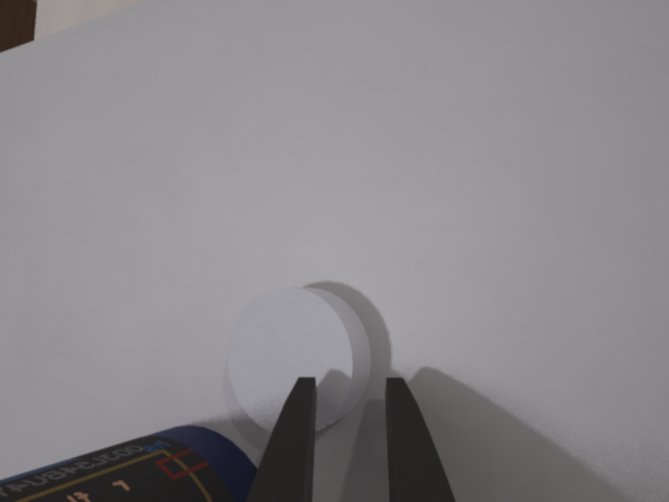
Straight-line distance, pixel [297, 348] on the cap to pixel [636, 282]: 8.3cm.
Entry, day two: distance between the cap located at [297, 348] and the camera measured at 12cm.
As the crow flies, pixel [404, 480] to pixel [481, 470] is 3.2cm.
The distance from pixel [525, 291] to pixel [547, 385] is 2.1cm.
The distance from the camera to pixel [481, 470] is 10.9cm.
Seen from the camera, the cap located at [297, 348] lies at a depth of 12cm.
